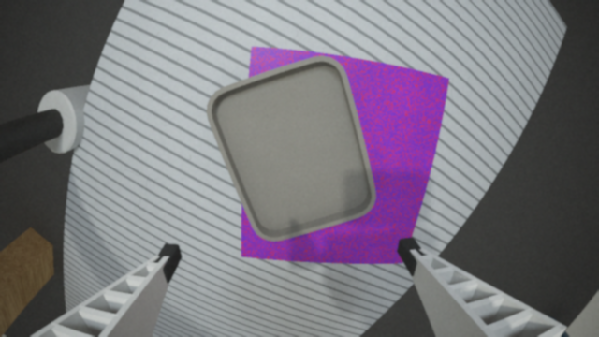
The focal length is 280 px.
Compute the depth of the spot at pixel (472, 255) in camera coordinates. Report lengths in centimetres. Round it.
roughly 130 cm
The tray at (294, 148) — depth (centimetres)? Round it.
roughly 32 cm
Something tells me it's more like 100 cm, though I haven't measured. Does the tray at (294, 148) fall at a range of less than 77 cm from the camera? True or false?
true
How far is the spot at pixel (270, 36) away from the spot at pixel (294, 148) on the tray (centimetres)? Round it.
roughly 13 cm
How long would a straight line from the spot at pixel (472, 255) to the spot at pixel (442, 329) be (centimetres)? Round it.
roughly 161 cm
